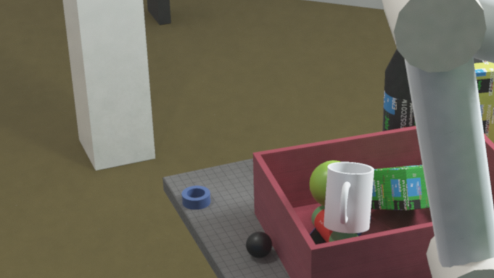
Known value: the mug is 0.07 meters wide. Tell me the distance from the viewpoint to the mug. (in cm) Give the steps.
Physical size: about 7.0 cm (from the question)
Endpoints: (325, 196), (370, 199)
Size in pixels = sqrt((370 - 325)^2 + (199 - 196)^2) = 45 px
Focal length: about 1110 px
Depth = focal length * physical size / size in pixels = 1110 * 7.0 / 45 = 172.7 cm
